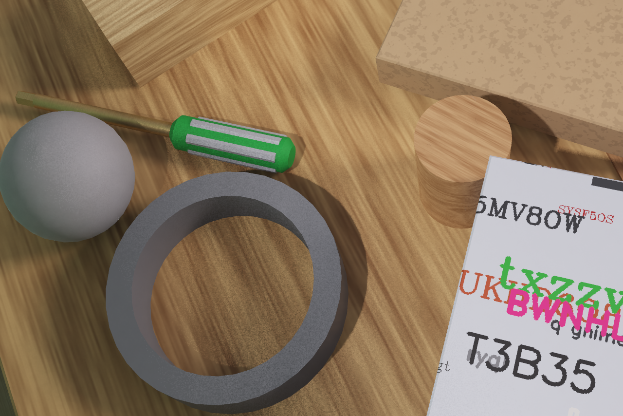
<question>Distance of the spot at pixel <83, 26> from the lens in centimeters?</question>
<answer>44</answer>
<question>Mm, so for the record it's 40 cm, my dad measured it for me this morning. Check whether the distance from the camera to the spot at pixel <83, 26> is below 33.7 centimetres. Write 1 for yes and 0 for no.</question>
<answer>0</answer>
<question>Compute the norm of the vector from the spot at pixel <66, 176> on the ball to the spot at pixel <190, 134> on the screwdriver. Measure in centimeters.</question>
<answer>5.7</answer>
